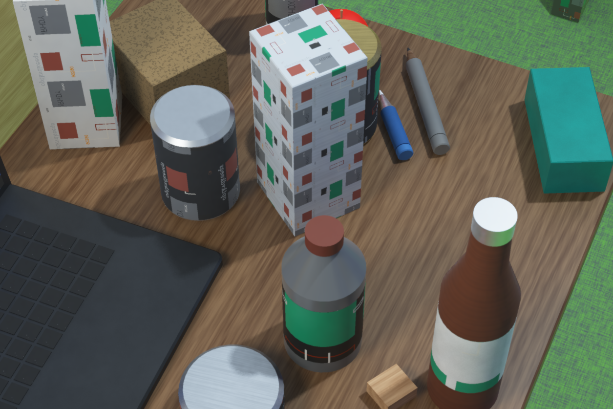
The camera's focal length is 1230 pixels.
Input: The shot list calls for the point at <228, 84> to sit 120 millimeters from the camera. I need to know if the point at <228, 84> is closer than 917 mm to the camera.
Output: nope
